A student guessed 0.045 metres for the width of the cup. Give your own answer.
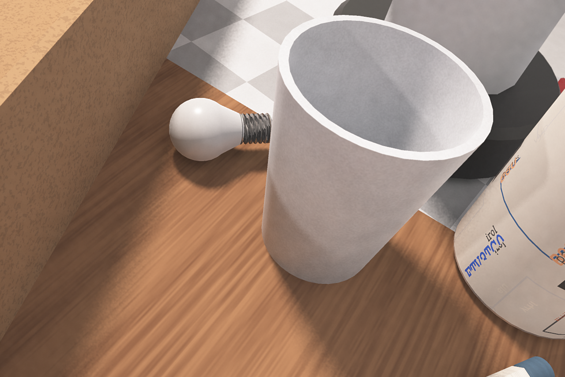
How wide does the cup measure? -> It's about 0.061 metres across.
